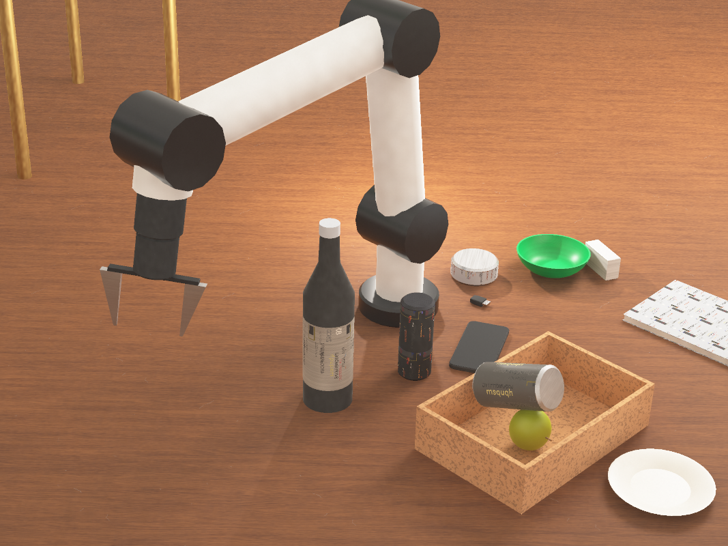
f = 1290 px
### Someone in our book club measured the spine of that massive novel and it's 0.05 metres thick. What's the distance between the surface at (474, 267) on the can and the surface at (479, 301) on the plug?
Approximately 0.08 metres.

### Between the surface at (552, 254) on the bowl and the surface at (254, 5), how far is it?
That's roughly 1.62 metres.

